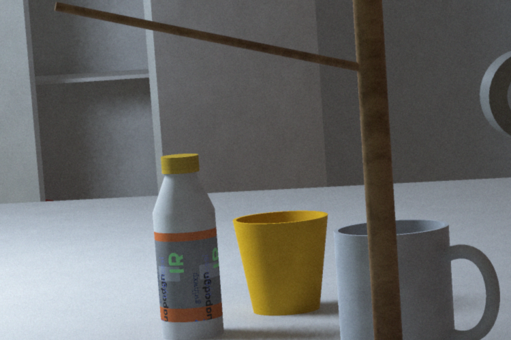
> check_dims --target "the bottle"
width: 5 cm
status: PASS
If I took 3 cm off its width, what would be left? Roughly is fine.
2 cm
